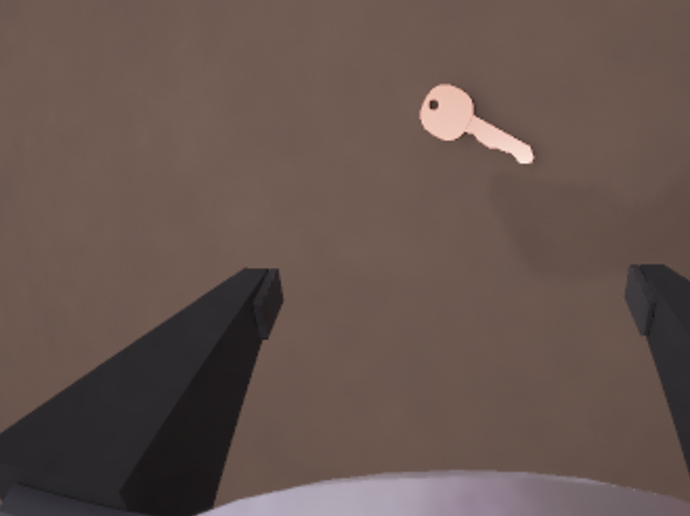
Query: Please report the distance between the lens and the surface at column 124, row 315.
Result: roughly 32 centimeters
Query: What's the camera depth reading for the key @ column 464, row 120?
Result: roughly 20 centimeters
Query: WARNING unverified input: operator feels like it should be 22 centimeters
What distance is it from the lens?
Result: roughly 20 centimeters
